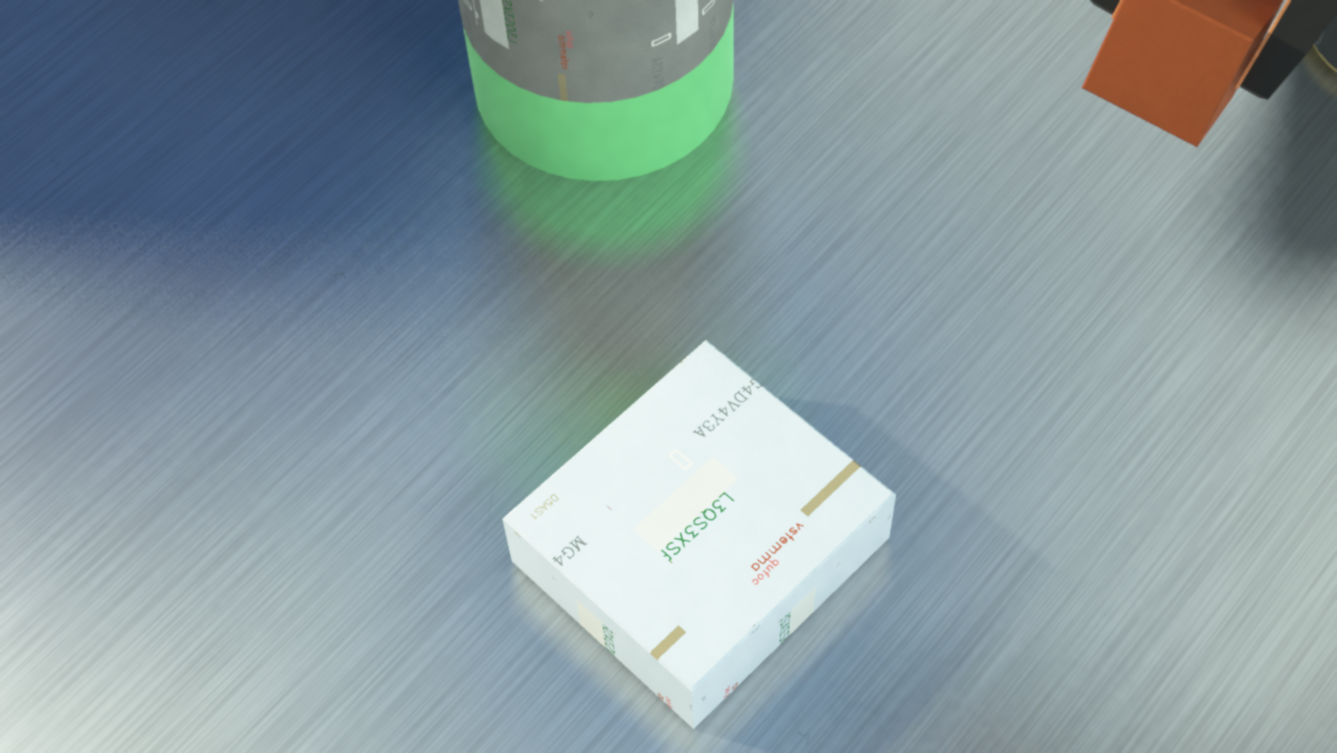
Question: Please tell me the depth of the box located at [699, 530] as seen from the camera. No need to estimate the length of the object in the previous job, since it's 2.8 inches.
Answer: 21 inches or so.

